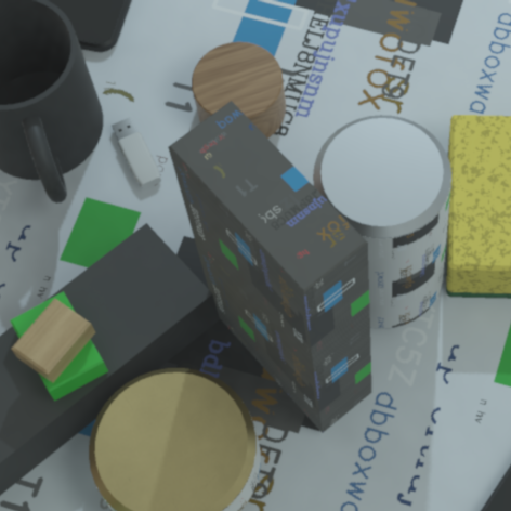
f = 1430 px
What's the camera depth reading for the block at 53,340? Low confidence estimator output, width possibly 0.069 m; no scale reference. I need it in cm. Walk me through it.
True size ~ 3.4 cm
Opposite edges: (31, 366), (76, 313)
Size in the image = sqrt((76 - 31)**2 + (366 - 313)**2) = 70 px
Depth = focal length * true size / size in the image = 1430 * 3.4 / 70 = 69.5 cm
